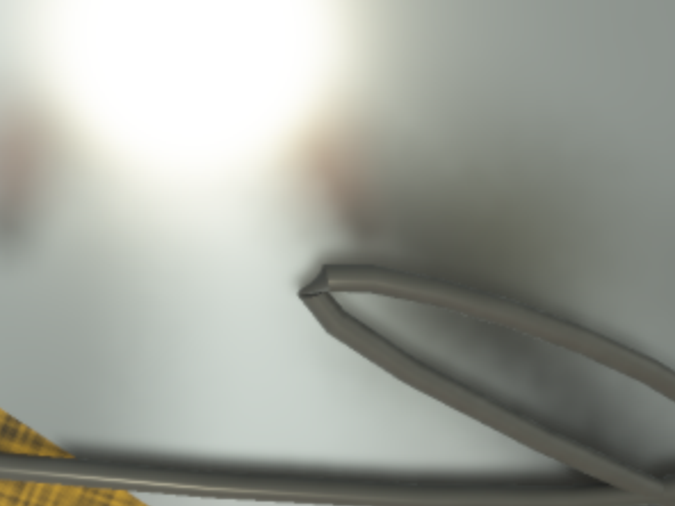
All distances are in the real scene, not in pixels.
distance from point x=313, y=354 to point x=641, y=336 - 6.7 cm
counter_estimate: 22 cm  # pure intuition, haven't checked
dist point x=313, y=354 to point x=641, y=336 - 6.7 cm
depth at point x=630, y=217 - 17.6 cm
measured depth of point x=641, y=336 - 18.6 cm
